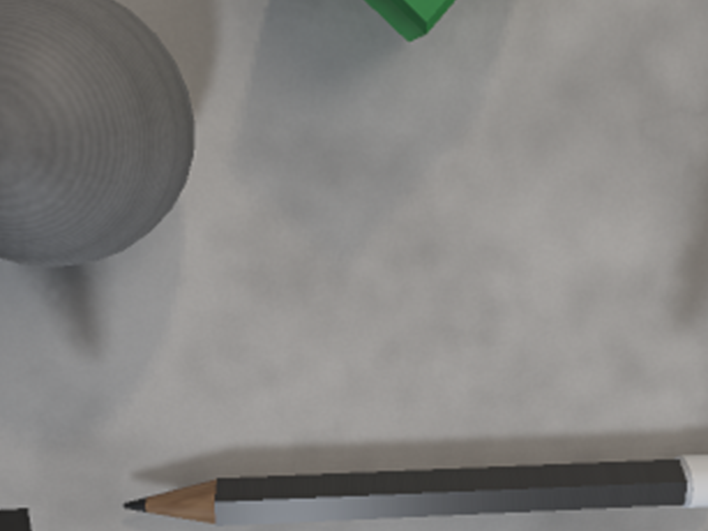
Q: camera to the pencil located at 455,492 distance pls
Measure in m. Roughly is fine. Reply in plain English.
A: Estimated at 0.14 meters.
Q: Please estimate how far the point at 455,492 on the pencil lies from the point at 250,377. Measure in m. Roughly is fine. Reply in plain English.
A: My estimate is 0.04 meters.
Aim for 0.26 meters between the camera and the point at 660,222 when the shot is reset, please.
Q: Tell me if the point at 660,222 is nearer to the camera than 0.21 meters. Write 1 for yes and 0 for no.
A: 1
